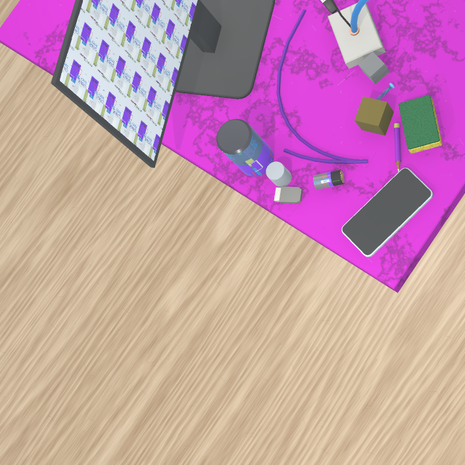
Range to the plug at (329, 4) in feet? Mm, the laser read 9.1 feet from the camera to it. 9.1 feet
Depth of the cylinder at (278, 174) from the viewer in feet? 8.7 feet
